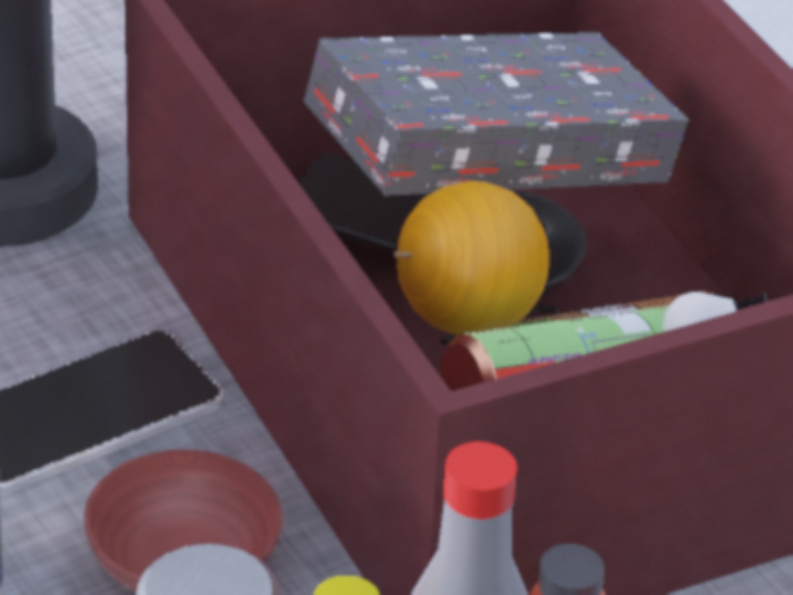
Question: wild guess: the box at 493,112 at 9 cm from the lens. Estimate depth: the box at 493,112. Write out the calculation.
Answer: Actual size ~ 19.5 cm
Endpoints: (318, 117), (677, 109)
Size in pixels = sqrt((677 - 318)**2 + (117 - 109)**2) = 359 px
Focal length ~ 3070 px
Depth = focal length * actual size / size in pixels = 3070 * 19.5 / 359 = 166.8 cm
